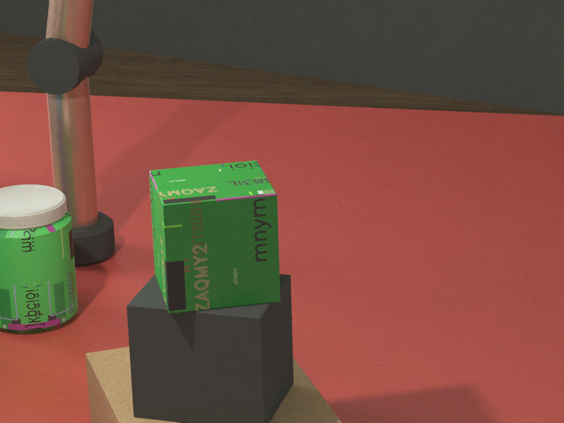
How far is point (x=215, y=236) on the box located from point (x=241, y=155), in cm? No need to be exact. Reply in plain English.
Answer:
About 77 cm.
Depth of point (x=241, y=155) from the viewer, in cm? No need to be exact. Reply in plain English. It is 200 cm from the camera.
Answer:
200 cm, going by the figure you gave.
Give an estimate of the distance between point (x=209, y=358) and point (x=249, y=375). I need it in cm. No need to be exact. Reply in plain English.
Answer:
Straight line: 3 cm.
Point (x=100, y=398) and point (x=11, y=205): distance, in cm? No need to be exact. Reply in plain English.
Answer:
I get 27 cm.
